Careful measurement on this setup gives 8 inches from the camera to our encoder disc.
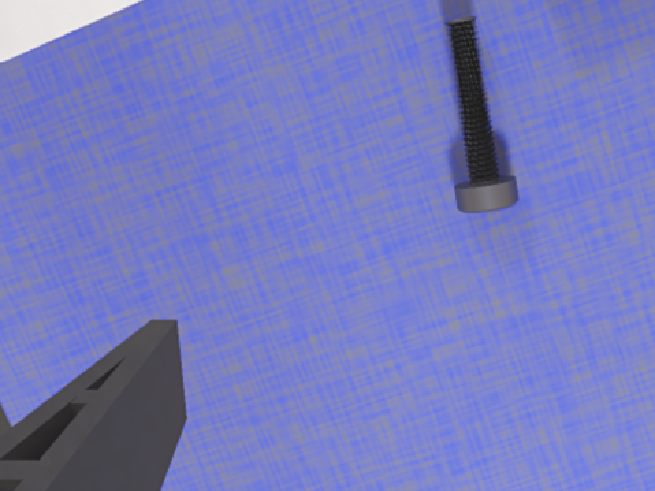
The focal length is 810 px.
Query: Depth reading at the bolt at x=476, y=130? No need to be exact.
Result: 11 inches.
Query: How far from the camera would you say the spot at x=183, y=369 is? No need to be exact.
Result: Around 13 inches.
